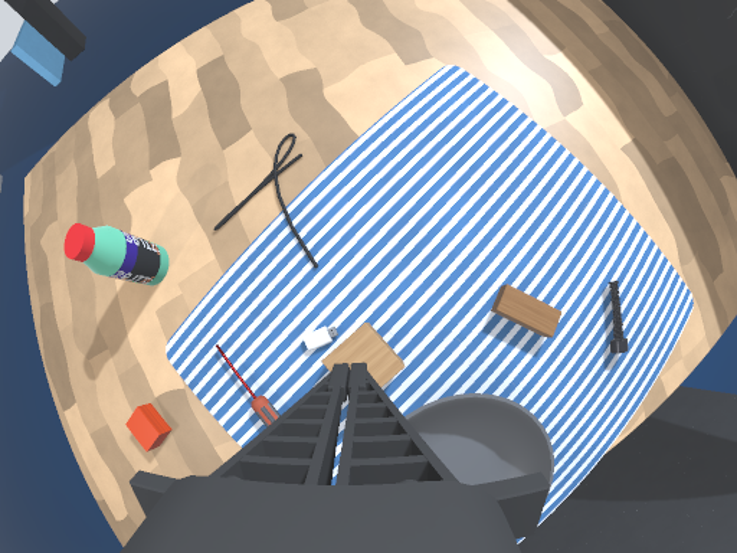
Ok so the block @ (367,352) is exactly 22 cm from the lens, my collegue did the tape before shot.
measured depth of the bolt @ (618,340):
23.2 cm.
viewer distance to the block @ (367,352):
22 cm.
